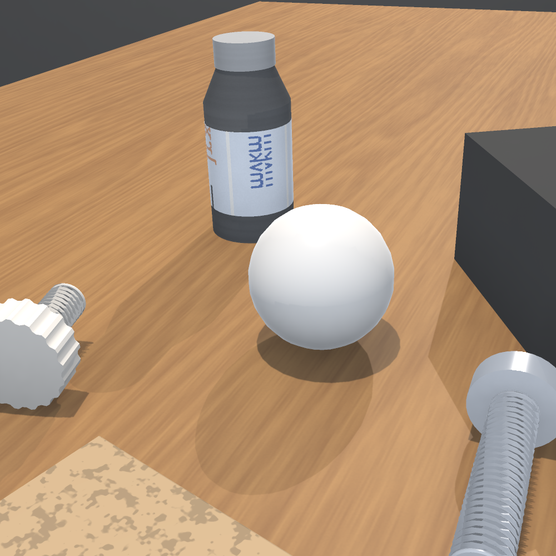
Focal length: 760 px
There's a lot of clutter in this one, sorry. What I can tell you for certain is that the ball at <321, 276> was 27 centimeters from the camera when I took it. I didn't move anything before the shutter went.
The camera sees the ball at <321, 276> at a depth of 27 centimeters.
